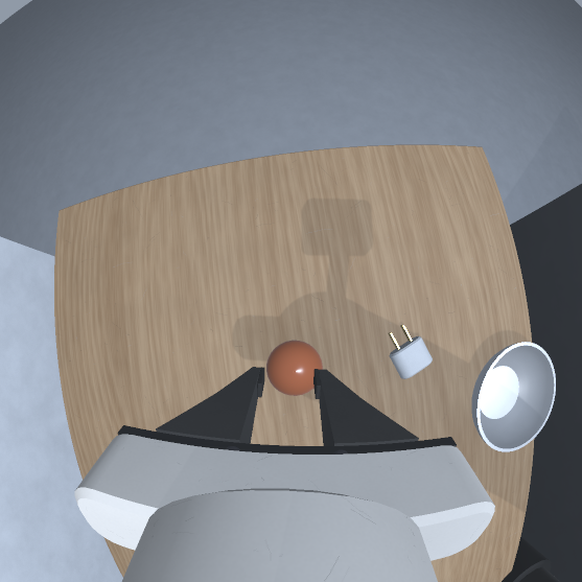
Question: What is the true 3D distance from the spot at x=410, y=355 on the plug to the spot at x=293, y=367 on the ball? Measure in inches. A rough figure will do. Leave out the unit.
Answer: 4

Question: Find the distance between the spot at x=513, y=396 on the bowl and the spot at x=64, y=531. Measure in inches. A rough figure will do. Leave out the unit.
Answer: 26

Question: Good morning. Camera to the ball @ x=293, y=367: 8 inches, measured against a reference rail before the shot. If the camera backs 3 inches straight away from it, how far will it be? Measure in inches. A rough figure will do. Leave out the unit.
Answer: 11

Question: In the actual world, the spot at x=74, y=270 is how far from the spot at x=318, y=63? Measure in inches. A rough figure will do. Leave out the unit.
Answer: 48

